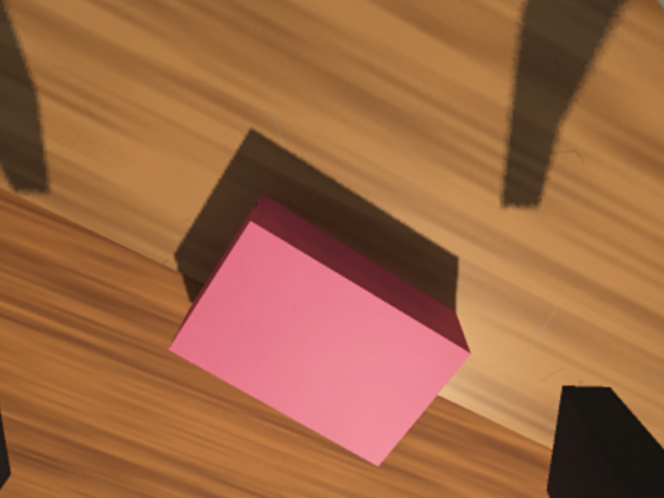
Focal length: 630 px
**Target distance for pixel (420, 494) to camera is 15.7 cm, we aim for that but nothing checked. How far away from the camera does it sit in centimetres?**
18.9 cm.

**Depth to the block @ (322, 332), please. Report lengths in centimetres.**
14.5 cm.

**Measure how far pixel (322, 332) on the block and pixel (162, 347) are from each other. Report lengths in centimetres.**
5.3 cm.

